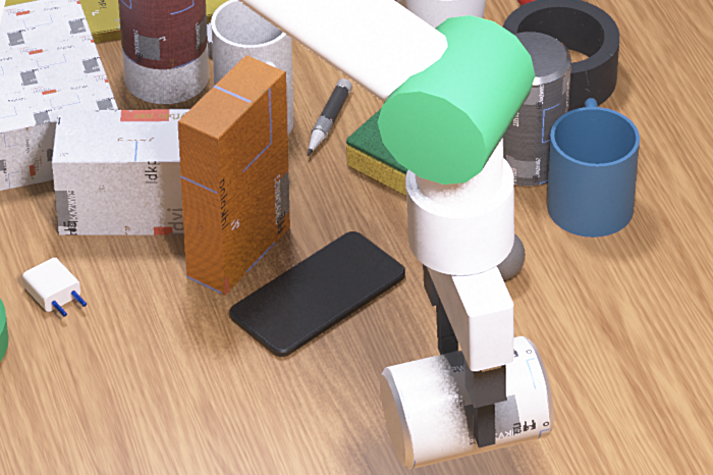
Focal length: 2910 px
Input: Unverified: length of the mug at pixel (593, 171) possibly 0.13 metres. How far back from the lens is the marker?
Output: ~2.52 metres
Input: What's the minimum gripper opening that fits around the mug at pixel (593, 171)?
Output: ~0.07 metres
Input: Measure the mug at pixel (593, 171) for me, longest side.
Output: ~0.11 metres
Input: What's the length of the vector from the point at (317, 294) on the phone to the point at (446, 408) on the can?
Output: ~0.32 metres
